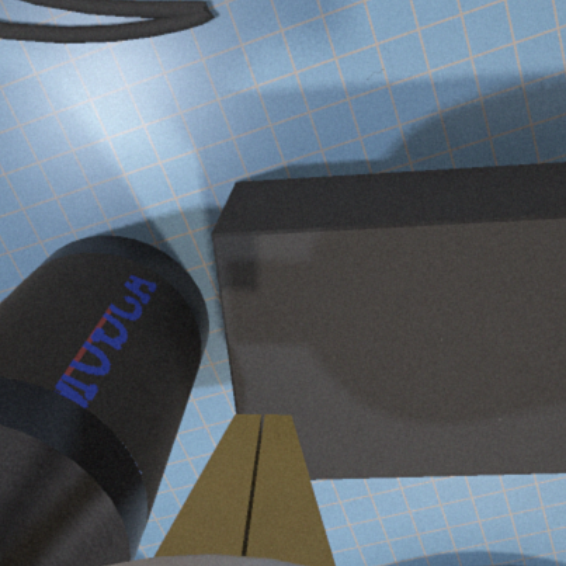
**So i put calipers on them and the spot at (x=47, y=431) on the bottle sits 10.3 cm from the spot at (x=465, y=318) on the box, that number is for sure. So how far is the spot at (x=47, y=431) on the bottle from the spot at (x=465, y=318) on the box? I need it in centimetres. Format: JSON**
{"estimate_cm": 10.3}

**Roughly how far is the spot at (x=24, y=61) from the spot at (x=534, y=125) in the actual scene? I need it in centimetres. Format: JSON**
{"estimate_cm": 15.6}

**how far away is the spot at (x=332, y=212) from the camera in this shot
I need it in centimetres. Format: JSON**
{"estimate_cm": 16.5}

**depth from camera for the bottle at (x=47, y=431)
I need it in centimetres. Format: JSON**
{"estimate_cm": 12.9}

